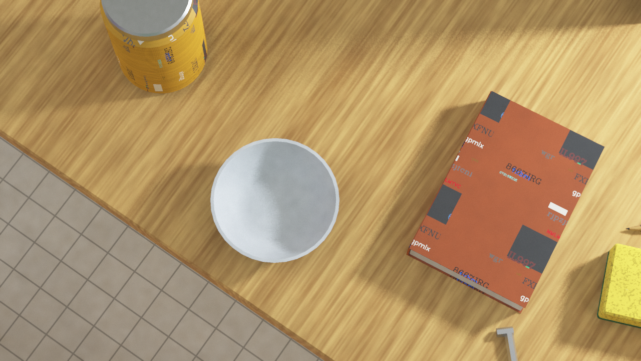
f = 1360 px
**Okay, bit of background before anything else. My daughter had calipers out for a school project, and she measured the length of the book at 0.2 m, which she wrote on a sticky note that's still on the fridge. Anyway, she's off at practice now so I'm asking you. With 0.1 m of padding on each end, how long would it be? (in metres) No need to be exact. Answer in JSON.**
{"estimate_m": 0.4}

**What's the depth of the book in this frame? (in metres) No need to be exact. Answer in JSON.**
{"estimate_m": 1.4}

